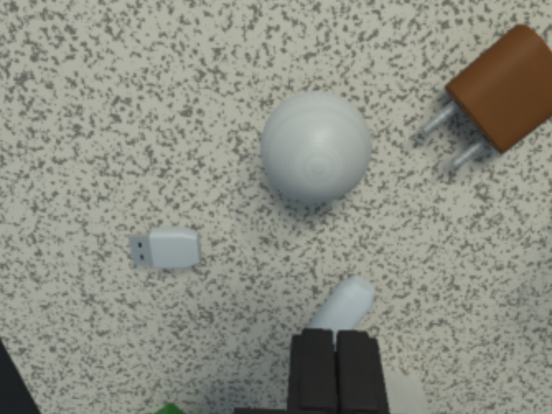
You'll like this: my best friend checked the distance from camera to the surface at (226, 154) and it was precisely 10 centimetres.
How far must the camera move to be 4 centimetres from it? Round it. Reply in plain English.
That comes to 6 centimetres.
